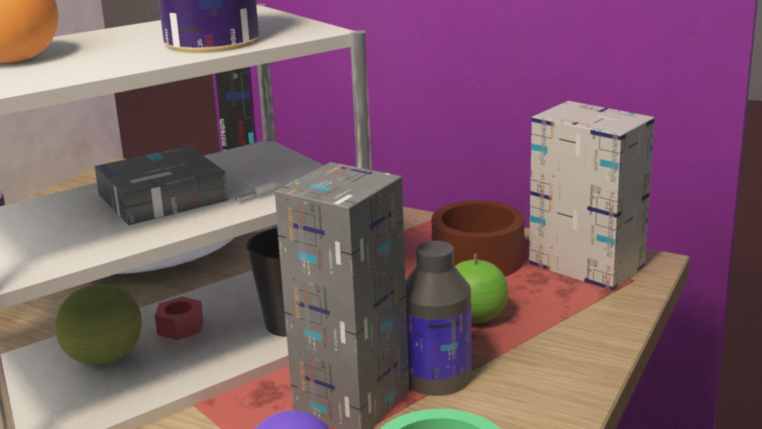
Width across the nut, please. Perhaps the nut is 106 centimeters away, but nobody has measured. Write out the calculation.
Depth ~ 84.0 cm
Endpoints: (155, 321), (202, 315)
Apparent size = sqrt((202 - 155)**2 + (321 - 315)**2) = 47 px
Focal length ~ 940 px
True size = depth * apparent size / focal length = 84.0 * 47 / 940 = 4.2 cm
